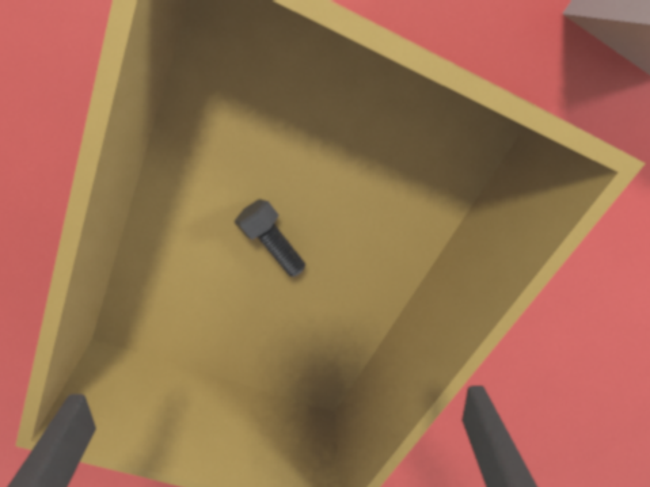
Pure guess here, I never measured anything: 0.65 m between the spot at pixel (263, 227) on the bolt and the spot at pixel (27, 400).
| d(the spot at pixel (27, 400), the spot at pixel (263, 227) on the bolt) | 0.109 m. |
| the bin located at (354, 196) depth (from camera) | 0.203 m. |
